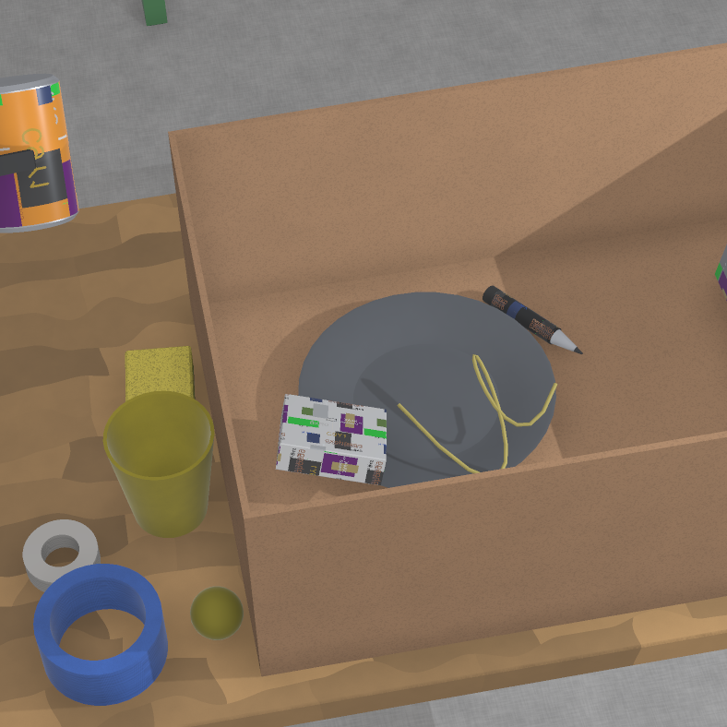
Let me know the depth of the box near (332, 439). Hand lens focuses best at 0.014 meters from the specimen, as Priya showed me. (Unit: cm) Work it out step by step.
Actual size ≈ 8.9 cm
Endpoints: (279, 431), (386, 447)
Apparent size = sqrt((386 - 279)^2 + (447 - 431)^2) = 108 px
Focal length ≈ 1830 px
Depth = focal length * actual size / apparent size = 1830 * 8.9 / 108 = 150.8 cm
